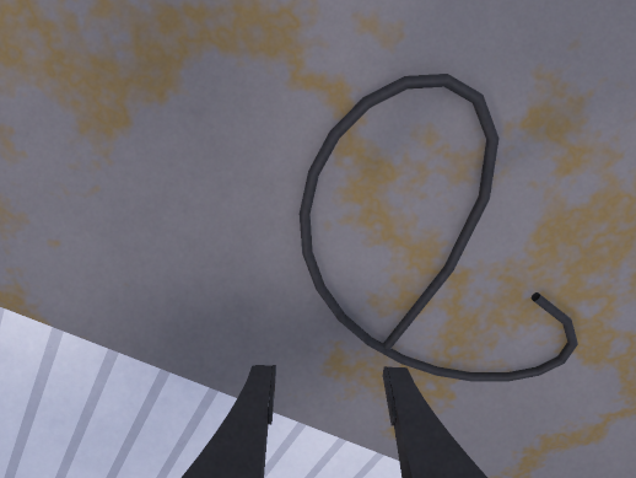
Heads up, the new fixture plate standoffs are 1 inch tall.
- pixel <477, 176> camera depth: 7 inches
